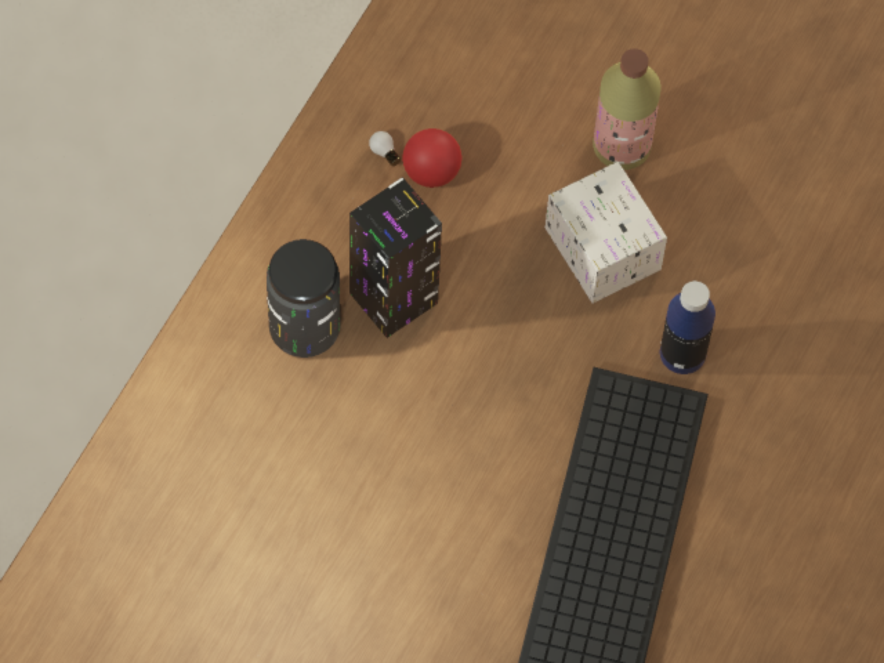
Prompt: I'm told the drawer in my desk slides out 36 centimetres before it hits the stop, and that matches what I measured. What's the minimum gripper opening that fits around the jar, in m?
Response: about 0.08 meters

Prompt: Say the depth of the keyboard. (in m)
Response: about 3.64 meters

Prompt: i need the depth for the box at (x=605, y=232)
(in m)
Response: about 3.72 meters

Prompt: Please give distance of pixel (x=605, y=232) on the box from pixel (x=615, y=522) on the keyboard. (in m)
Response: about 0.32 meters

